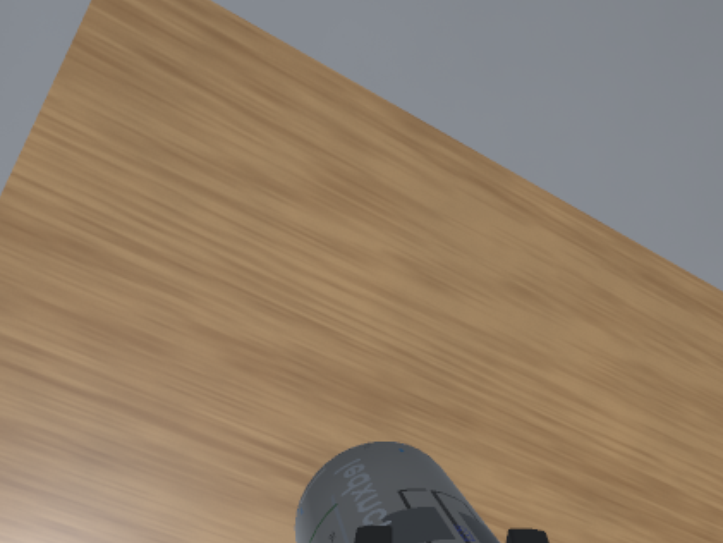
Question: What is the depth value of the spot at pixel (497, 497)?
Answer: 11.9 inches

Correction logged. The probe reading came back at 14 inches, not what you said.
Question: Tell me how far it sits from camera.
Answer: 14 inches

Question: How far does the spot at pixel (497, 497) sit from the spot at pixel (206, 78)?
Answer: 10.5 inches

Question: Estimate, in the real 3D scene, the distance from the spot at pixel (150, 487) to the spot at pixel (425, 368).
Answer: 5.9 inches

